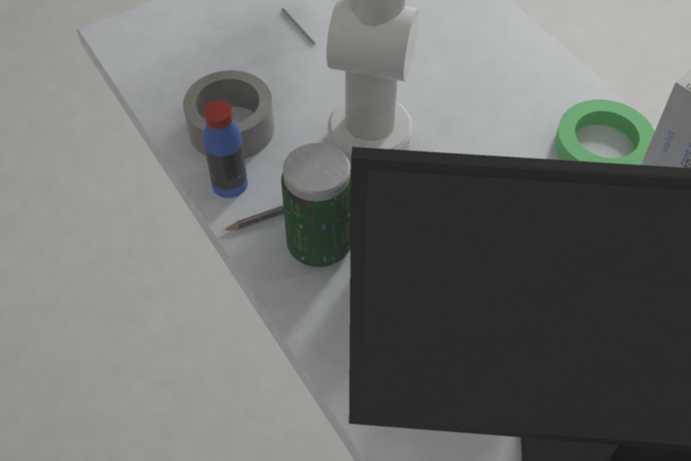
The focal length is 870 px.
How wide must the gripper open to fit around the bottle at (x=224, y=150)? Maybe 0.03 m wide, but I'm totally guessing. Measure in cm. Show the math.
Depth ≈ 95.4 cm
Opposite edges: (205, 152), (242, 146)
Span in pixels = √((242 − 205)² + (152 − 146)²) = 37 px
Physical span = depth × span in pixels ÷ focal length = 95.4 × 37 ÷ 870 = 4.1 cm
